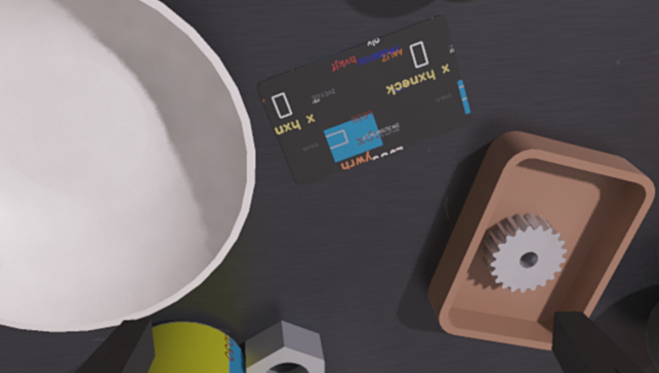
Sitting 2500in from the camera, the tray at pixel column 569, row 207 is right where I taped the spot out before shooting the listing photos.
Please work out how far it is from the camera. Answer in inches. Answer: Roughly 13in. The 2500in figure must have the wrong number or unit.
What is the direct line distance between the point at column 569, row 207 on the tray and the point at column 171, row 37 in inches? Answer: 8in.
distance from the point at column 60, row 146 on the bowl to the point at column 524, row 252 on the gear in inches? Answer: 9in.
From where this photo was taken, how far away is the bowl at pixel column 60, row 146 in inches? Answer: 11in.
